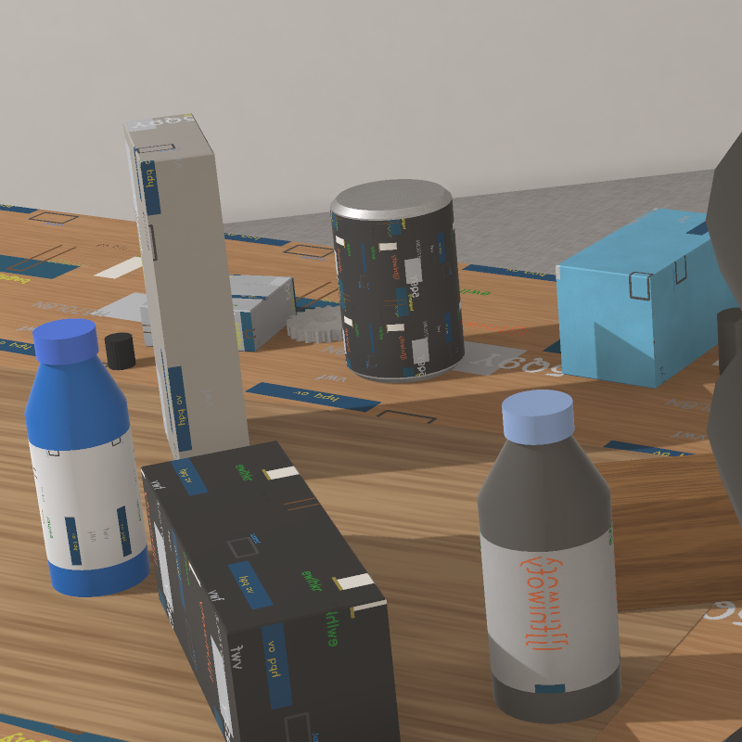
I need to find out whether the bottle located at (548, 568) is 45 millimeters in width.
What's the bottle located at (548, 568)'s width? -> approx. 56 millimeters
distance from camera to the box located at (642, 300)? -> approx. 1301 millimeters
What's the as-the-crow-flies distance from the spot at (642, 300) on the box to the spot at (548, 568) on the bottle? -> approx. 394 millimeters
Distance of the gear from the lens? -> approx. 1436 millimeters
